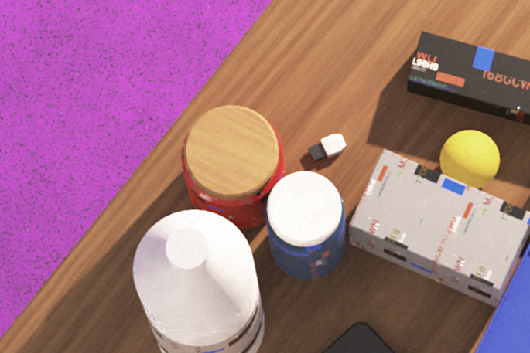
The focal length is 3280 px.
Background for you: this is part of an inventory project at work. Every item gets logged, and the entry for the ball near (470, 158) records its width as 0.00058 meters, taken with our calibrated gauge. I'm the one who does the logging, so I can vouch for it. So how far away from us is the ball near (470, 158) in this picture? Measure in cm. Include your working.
0.00058 meters can't be right, so I'll go by the picture.
Physical span: about 4.7 cm
Opposite edges: (443, 145), (498, 169)
Span in the image = sqrt((498 - 443)^2 + (169 - 145)^2) = 60 px
Depth = focal length * physical span / span in the image = 3280 * 4.7 / 60 = 256.9 cm
